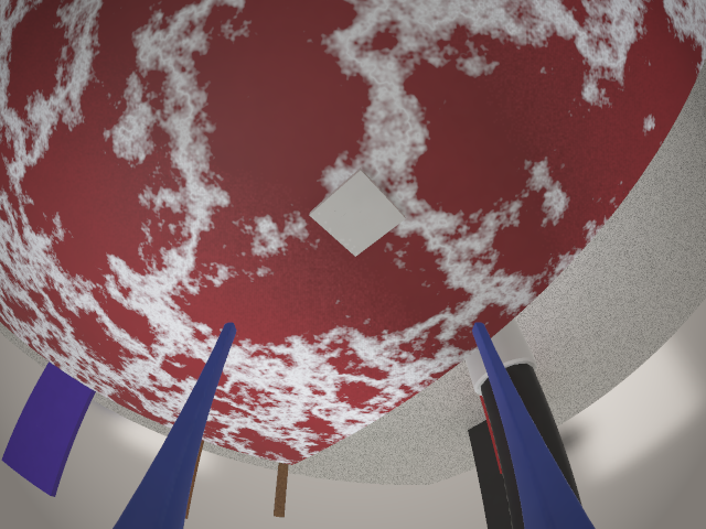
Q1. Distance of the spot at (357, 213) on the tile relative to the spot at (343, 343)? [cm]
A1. 14.8

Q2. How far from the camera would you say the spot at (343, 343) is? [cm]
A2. 29.1

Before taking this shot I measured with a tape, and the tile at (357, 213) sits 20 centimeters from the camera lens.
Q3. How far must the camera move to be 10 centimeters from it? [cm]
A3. 10

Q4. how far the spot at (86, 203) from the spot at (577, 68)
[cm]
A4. 42.1

